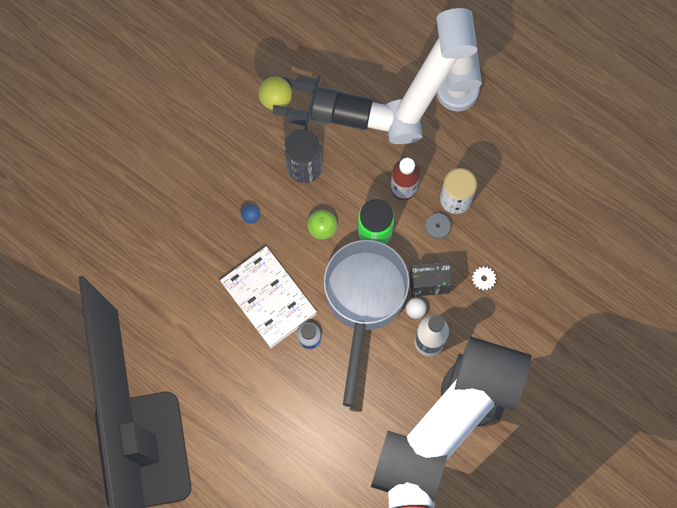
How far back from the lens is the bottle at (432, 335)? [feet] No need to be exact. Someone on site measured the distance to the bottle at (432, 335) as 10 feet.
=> 10 feet
